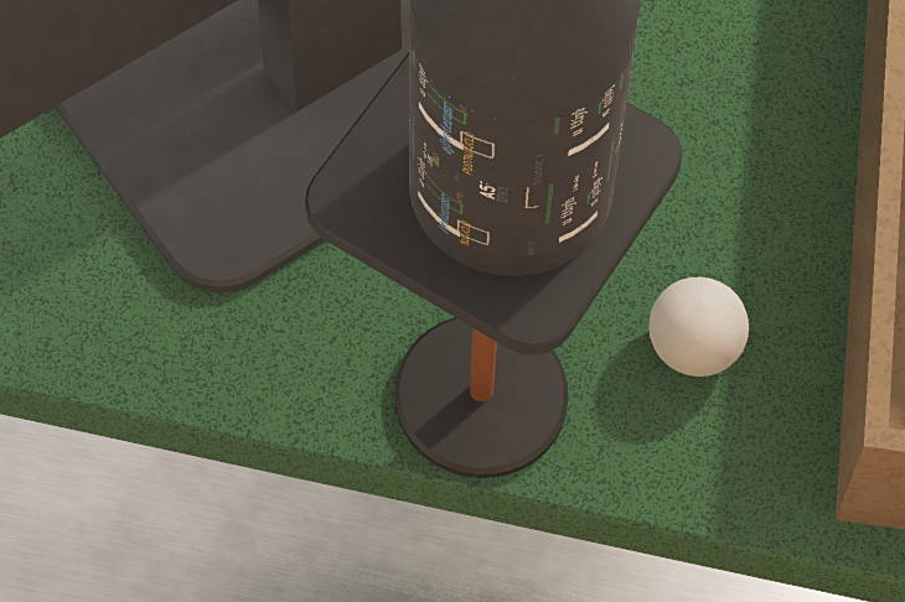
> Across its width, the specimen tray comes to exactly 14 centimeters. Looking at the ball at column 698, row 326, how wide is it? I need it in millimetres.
roughly 39 millimetres
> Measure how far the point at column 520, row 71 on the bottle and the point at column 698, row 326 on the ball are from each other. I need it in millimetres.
Close to 298 millimetres.
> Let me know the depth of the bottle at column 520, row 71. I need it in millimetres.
About 762 millimetres from the camera.
